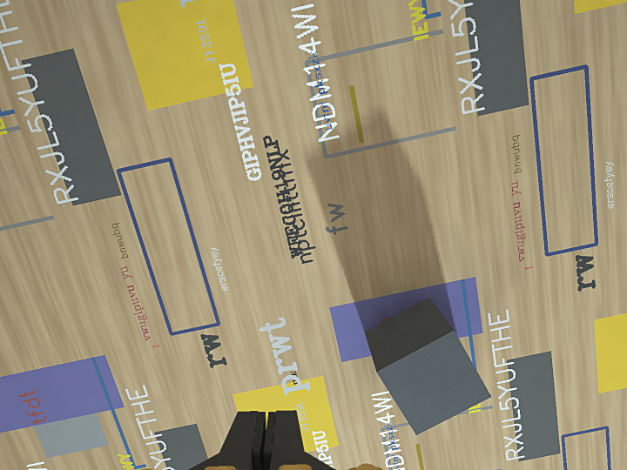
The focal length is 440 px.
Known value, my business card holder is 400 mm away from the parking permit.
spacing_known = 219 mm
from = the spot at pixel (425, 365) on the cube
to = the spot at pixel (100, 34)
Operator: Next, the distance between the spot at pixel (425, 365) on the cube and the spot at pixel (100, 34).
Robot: 219 mm
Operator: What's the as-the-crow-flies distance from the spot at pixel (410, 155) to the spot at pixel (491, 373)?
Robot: 137 mm
